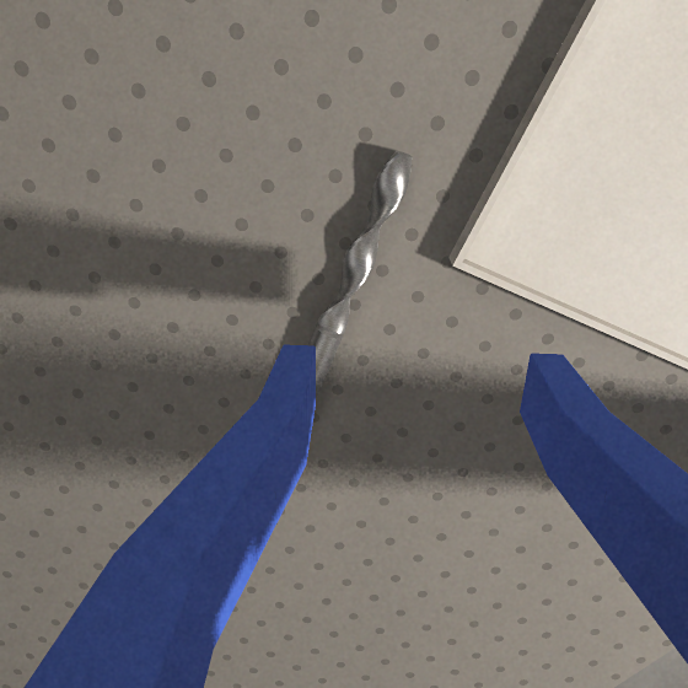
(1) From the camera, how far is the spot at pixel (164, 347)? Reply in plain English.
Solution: The camera is 0.24 meters from the spot at pixel (164, 347).
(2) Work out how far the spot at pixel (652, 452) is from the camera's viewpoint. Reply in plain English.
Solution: The spot at pixel (652, 452) sits about 0.119 meters away.
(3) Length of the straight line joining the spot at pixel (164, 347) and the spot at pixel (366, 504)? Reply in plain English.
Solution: Looks like 0.119 meters.
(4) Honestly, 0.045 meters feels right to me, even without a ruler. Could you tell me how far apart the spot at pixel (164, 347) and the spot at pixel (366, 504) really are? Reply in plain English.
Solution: Somewhere around 0.119 meters.
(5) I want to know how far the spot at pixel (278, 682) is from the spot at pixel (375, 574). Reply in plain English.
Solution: My estimate is 0.103 meters.
